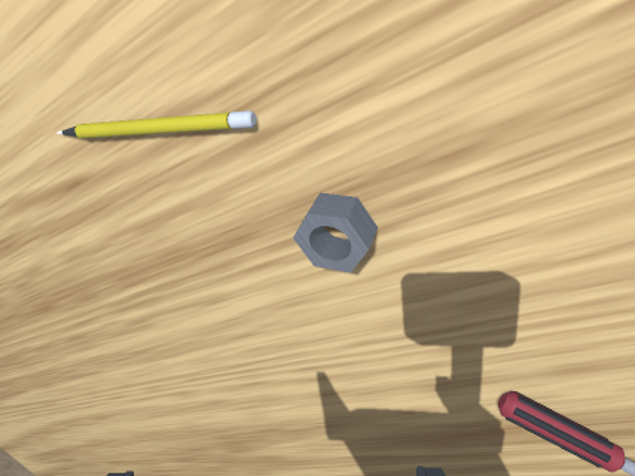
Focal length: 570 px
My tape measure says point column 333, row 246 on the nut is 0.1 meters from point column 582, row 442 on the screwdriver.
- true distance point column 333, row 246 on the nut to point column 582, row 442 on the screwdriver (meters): 0.1
